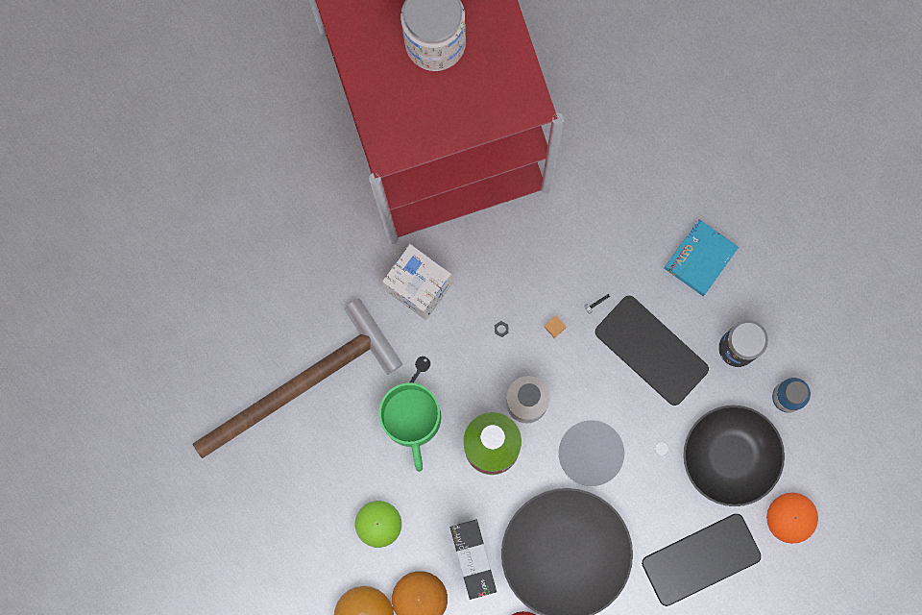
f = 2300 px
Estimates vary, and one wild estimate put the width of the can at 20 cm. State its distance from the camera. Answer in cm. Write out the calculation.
Physical span ~ 5.2 cm
Edges: (729, 329), (757, 357)
Apparent span = sqrt((757 - 729)**2 + (357 - 329)**2) = 40 px
Depth = focal length * physical span / apparent span = 2300 * 5.2 / 40 = 299.0 cm
